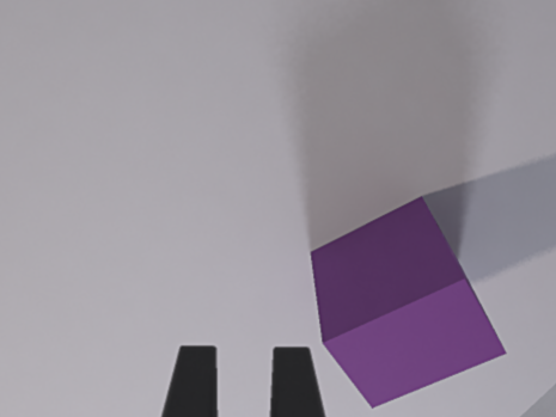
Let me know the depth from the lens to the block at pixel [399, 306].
around 21.1 cm
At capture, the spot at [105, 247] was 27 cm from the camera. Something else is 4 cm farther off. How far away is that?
31 cm
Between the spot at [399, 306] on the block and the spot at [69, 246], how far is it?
around 15.7 cm
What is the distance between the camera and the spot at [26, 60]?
around 22.4 cm
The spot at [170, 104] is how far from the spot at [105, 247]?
around 8.1 cm
